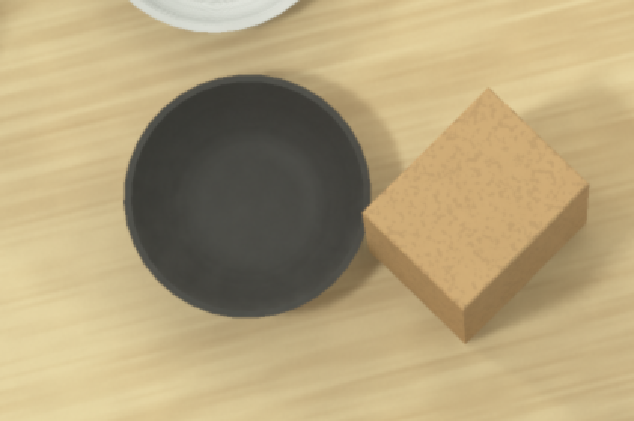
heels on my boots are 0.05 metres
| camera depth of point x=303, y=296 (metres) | 2.23 |
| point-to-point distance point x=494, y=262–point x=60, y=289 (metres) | 0.2 |
